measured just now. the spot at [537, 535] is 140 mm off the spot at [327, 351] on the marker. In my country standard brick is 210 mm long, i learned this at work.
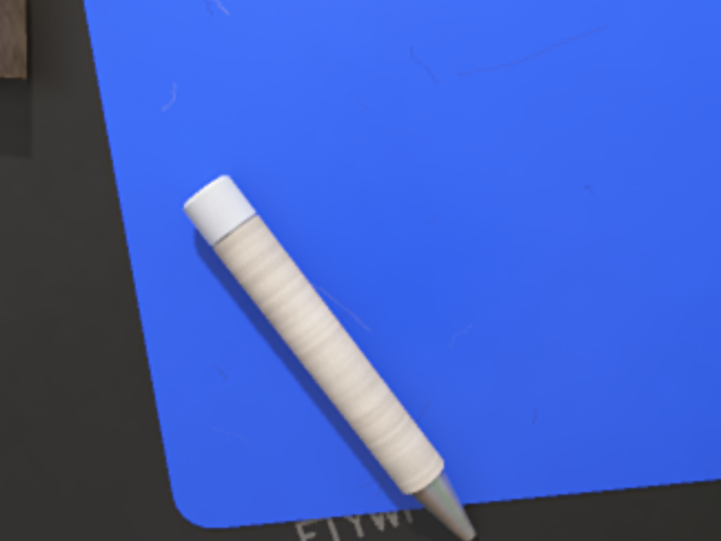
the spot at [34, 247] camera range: 339 mm
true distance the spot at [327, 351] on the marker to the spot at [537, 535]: 140 mm
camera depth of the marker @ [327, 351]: 318 mm
